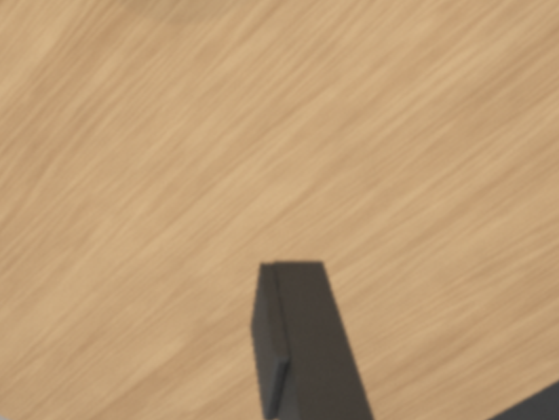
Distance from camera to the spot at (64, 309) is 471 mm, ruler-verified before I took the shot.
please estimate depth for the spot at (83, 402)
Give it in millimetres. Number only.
534

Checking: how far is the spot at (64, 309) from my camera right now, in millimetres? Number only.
471

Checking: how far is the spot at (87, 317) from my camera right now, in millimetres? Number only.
479

